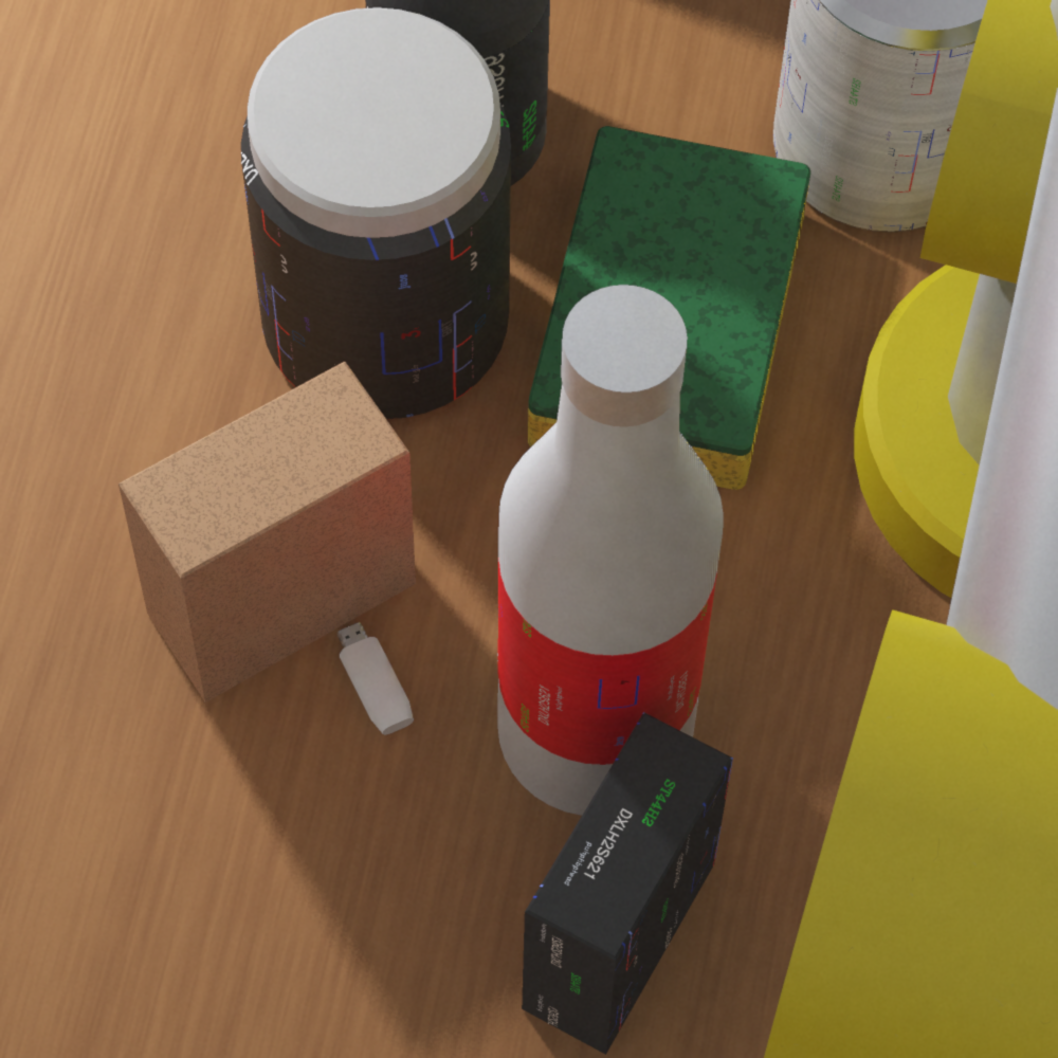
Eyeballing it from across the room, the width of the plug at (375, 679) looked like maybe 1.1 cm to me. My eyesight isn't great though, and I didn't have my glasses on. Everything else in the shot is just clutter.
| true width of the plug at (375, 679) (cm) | 1.3 |
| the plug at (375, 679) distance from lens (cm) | 95.4 |
